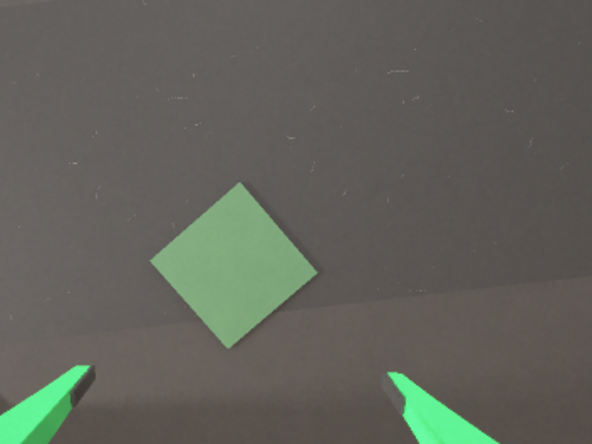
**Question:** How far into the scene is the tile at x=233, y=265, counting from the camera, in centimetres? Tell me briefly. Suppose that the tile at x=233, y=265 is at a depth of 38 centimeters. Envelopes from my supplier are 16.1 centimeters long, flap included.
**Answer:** The distance between the lens and the tile at x=233, y=265 is 38 centimeters.

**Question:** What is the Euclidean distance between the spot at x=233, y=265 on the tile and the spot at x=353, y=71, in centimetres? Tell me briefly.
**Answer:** The spot at x=233, y=265 on the tile and the spot at x=353, y=71 are 23.3 centimeters apart.

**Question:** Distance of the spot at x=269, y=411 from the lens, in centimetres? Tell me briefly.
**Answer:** The distance from the camera to the spot at x=269, y=411 is 38.4 centimeters.

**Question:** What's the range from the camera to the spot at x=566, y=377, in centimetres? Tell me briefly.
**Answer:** The spot at x=566, y=377 has a depth from the camera of 43.5 centimeters.

